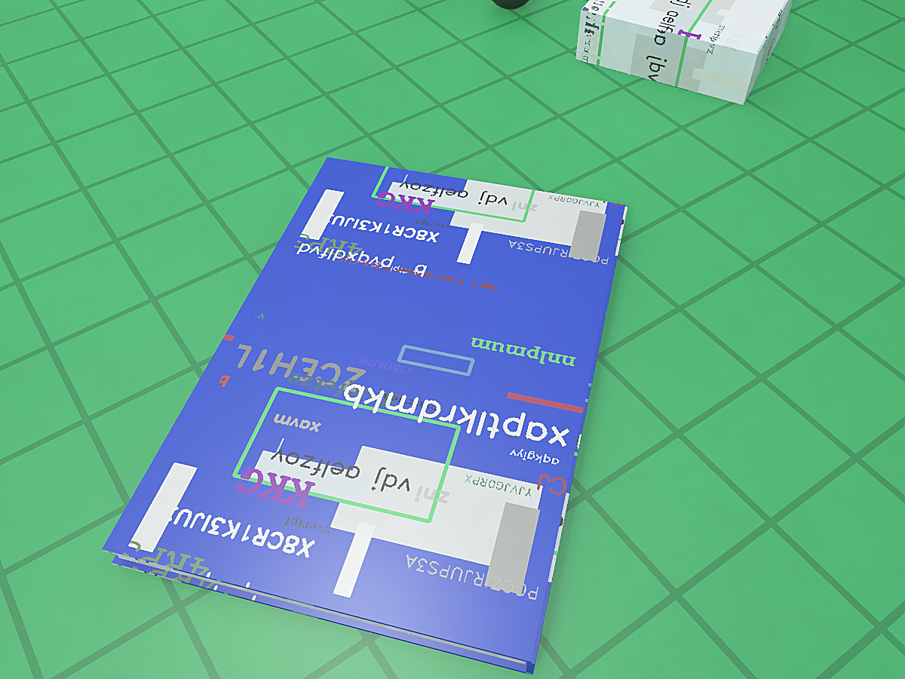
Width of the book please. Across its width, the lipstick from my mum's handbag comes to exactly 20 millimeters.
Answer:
~128 millimeters
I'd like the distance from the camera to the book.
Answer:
~275 millimeters
